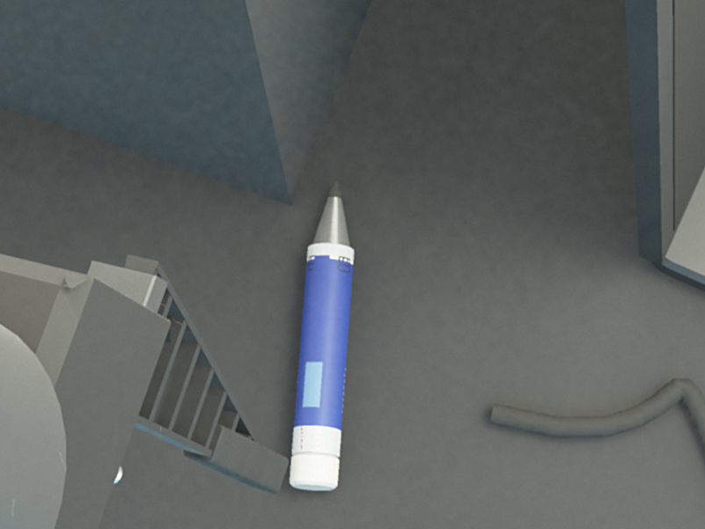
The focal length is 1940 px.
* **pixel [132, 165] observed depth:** 25.3in
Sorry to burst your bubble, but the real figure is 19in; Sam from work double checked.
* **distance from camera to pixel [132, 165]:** 19in
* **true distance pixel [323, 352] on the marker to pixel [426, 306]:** 1.2in
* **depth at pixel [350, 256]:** 18.4in
